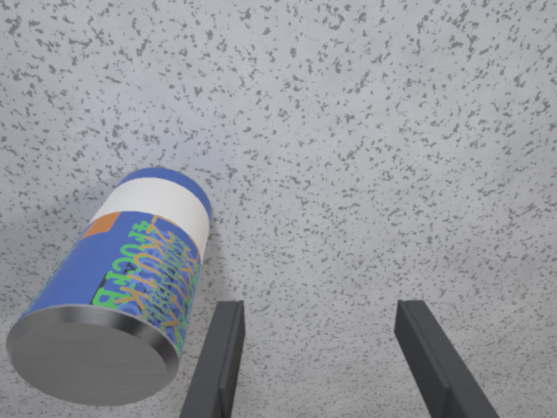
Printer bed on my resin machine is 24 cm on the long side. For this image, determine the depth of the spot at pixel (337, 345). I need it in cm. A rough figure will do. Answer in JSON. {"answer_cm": 34}
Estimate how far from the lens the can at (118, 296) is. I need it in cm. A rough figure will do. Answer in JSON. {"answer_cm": 13}
